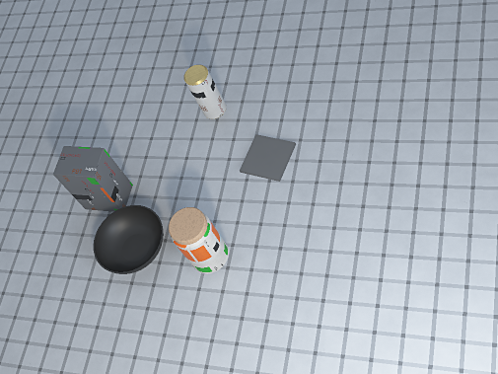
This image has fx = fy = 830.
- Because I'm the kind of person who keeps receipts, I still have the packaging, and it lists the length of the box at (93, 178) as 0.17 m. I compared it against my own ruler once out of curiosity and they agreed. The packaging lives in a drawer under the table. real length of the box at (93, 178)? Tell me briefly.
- 0.17 m.
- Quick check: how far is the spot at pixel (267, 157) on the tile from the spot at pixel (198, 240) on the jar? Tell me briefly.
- 0.28 m
